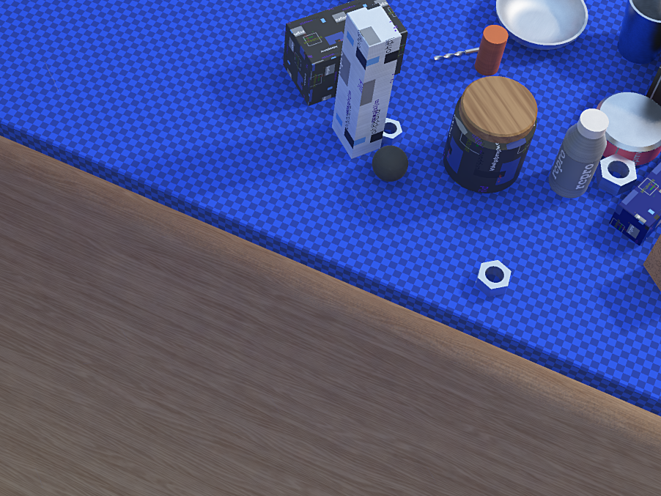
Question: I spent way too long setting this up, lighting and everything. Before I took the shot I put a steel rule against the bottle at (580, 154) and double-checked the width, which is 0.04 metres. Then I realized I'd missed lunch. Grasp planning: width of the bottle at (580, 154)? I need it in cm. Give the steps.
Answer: Physical size ≈ 4.0 cm (as stated)
Answer: 4.0 cm
